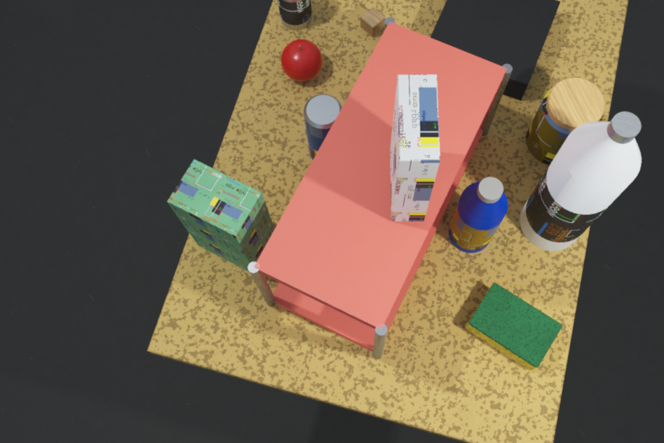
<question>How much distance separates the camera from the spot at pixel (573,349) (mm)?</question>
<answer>roughly 1647 mm</answer>
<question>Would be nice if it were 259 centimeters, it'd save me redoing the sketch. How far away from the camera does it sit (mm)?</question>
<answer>roughly 1647 mm</answer>
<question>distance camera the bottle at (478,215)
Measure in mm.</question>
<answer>roughly 902 mm</answer>
